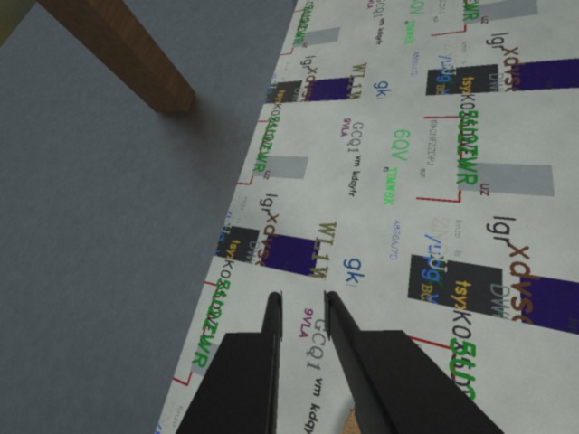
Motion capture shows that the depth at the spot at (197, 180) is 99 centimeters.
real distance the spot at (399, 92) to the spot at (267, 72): 106 centimeters
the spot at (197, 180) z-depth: 99 centimeters
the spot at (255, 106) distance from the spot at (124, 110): 83 centimeters
